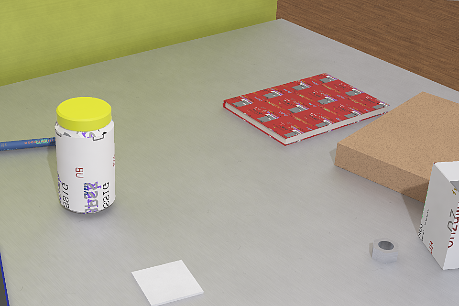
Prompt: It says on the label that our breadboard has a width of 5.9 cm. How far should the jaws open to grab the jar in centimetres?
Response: 6.1 cm

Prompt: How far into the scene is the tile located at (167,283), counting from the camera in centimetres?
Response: 75.3 cm

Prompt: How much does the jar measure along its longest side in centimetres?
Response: 12.7 cm

